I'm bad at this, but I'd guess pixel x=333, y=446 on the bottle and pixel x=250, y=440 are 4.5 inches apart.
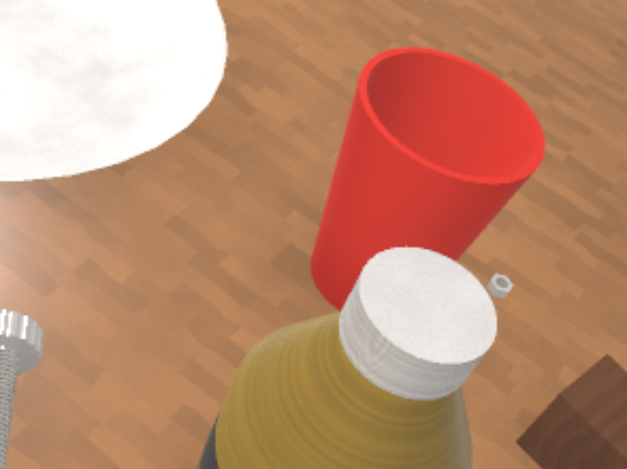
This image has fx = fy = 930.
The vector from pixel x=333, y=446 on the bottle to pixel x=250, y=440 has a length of 0.8 inches.
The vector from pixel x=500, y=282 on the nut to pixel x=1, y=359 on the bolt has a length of 8.8 inches.
